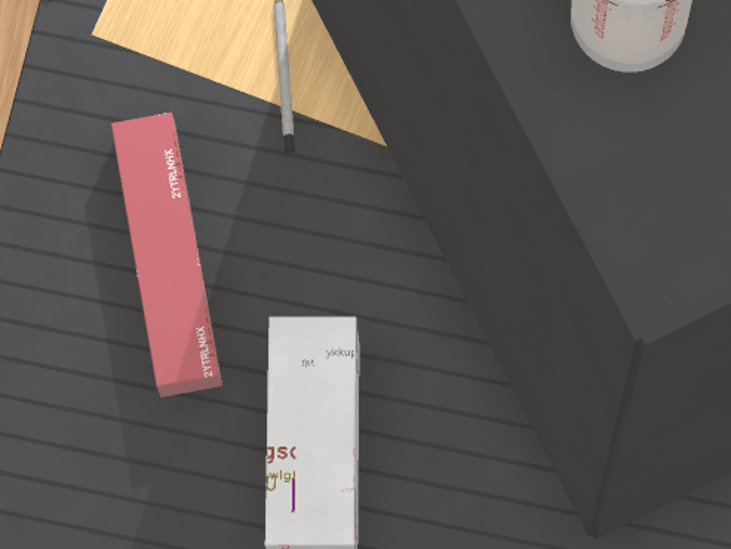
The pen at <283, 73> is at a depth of 2.36 m.
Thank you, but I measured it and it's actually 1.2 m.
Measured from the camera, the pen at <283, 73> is 1.2 m away.
